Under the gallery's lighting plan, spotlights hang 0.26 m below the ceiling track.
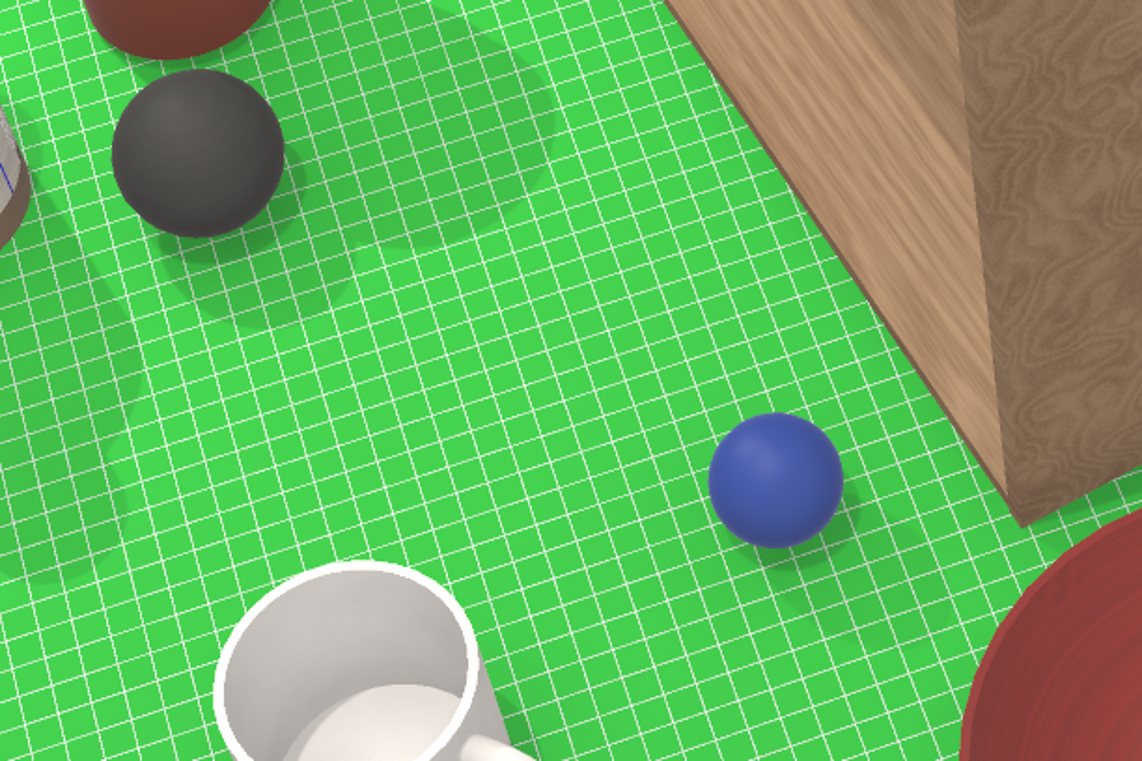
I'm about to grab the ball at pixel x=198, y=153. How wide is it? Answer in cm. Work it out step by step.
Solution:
Distance from the camera: about 132.5 cm
Edges: (138, 93), (258, 213)
Size in pixels = sqrt((258 - 138)^2 + (213 - 93)^2) = 170 px
Focal length: about 4000 px
Real size = distance from the camera * size in pixels / focal length = 132.5 * 170 / 4000 = 5.6 cm
